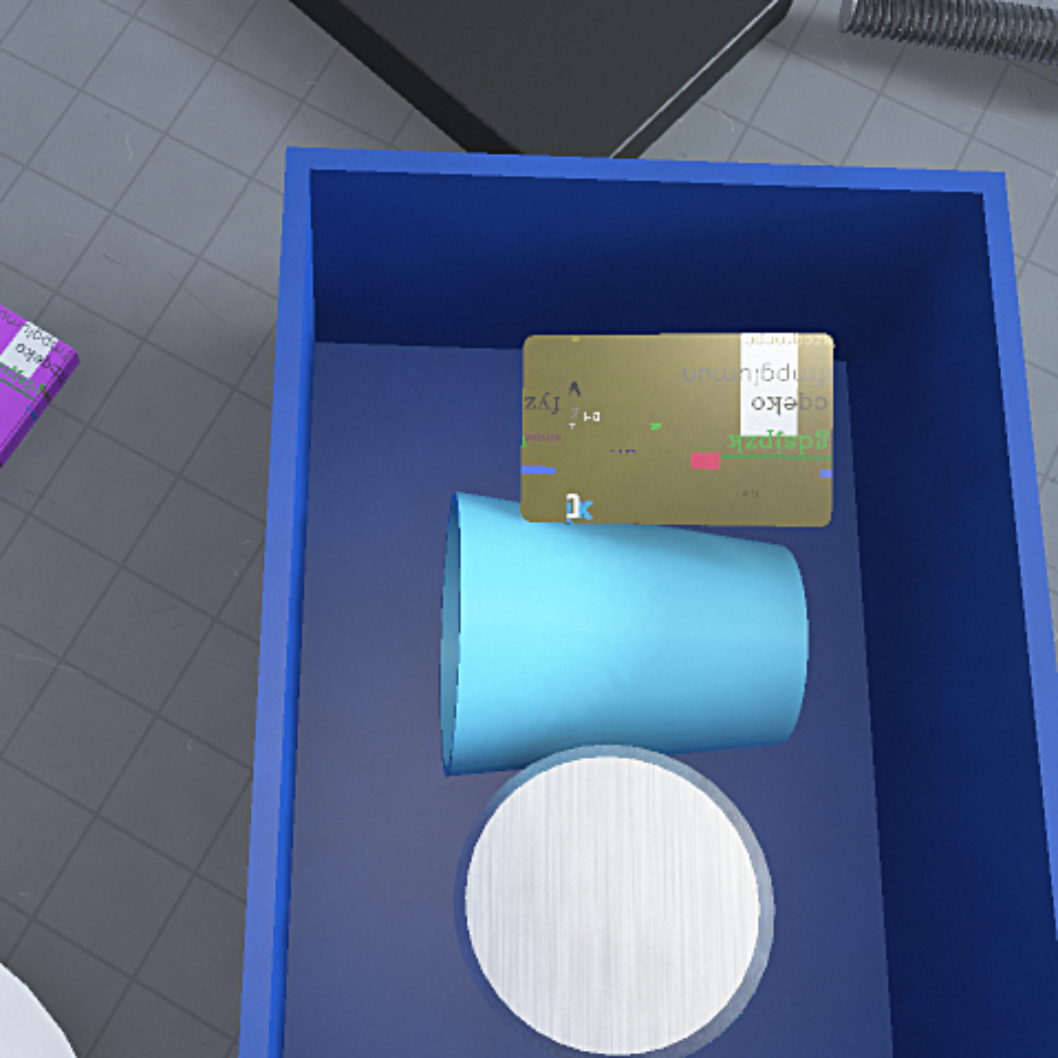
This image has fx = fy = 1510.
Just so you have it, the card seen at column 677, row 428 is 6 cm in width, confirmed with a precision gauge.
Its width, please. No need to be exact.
6 cm
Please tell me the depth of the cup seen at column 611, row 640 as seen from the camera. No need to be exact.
47 cm
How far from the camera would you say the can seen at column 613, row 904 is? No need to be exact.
45 cm
